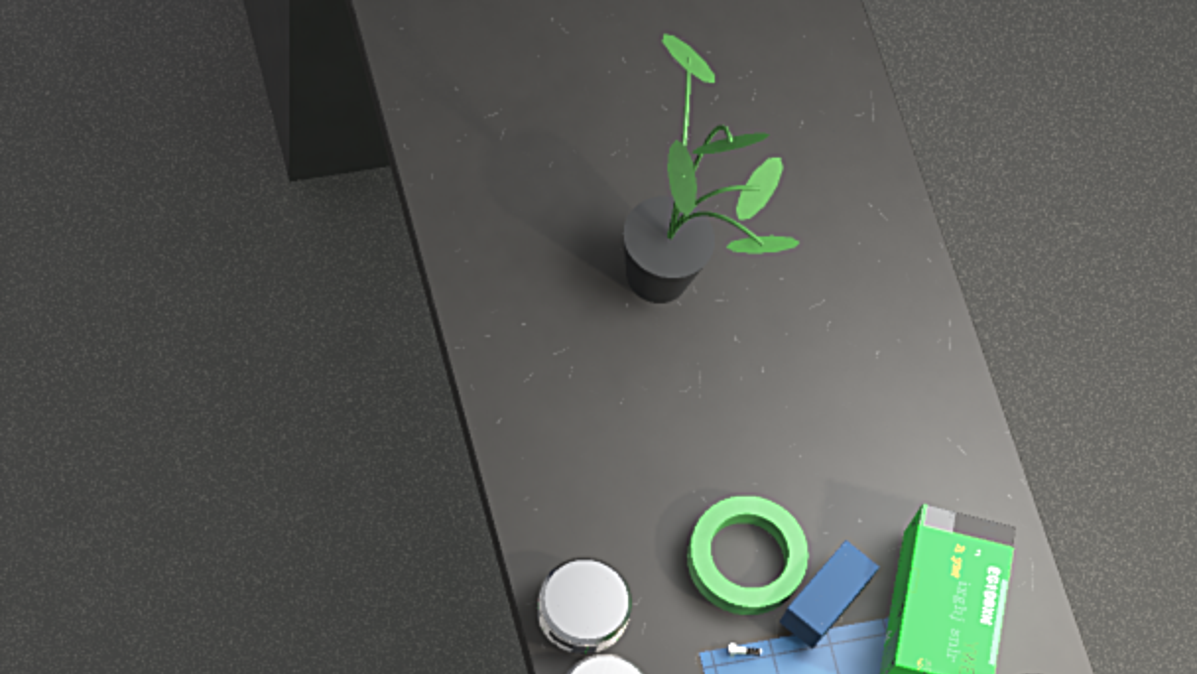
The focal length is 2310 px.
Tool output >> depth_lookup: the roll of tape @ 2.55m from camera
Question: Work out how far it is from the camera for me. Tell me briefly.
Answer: The camera depth at the roll of tape is 2.55m.

